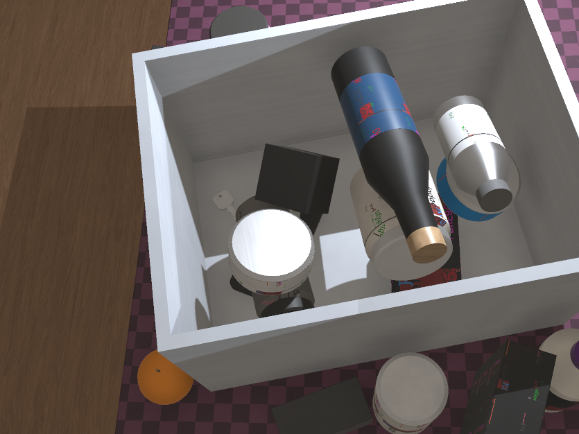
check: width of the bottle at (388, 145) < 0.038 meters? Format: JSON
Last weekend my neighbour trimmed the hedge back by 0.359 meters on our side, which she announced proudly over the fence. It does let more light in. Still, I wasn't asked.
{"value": false}
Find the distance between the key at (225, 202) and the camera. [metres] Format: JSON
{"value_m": 0.823}
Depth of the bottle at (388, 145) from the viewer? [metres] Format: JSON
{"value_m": 0.586}
